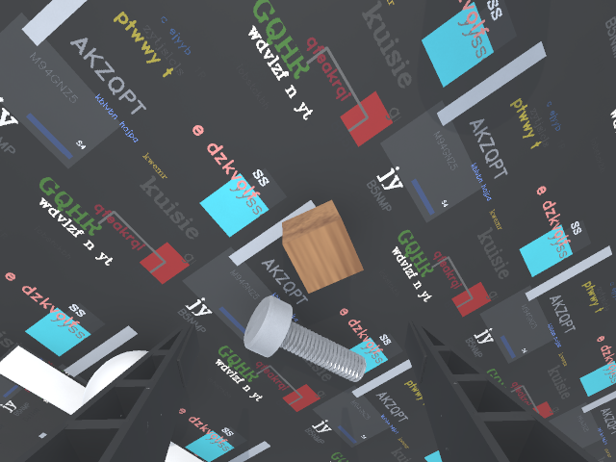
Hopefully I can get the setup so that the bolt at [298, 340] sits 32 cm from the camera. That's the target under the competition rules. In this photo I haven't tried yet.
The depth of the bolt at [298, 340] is 22 cm.
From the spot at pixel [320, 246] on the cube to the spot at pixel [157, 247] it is 11 cm.
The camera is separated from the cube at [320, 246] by 19 cm.
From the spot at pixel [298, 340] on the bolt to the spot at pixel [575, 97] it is 23 cm.
